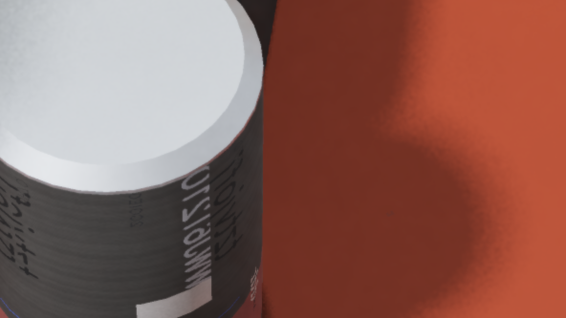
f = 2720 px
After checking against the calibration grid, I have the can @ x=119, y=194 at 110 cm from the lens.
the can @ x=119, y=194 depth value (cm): 110
